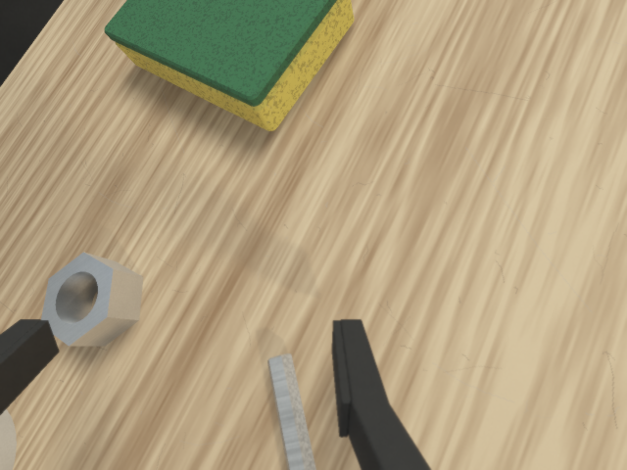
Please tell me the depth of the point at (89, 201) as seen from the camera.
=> 6.9 inches
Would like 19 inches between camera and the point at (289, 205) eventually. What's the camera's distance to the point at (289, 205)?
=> 5.6 inches
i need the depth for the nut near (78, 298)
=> 5.8 inches
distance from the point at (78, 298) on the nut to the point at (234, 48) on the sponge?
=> 4.9 inches
